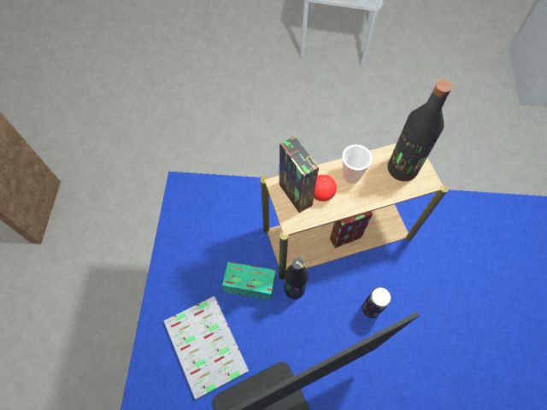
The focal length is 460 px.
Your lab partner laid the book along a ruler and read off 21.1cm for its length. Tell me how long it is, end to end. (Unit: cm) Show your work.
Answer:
Physical span ≈ 21.1 cm (as stated)
So the length is 21.1 cm.
